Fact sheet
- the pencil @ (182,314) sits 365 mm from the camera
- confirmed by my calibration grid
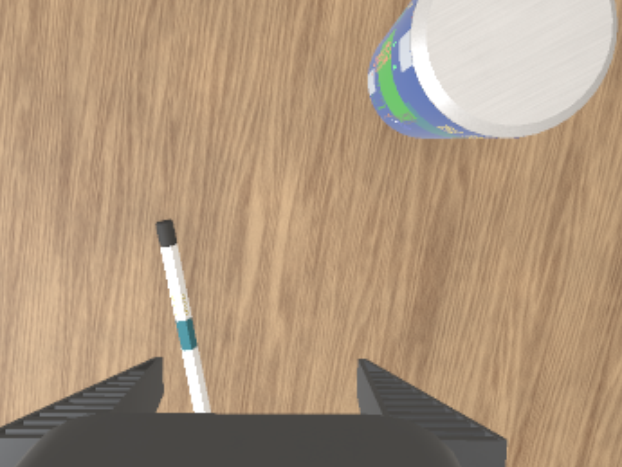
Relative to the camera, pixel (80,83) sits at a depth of 342 mm.
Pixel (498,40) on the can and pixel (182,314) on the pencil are 285 mm apart.
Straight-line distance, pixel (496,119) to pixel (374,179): 164 mm.
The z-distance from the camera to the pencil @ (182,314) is 365 mm.
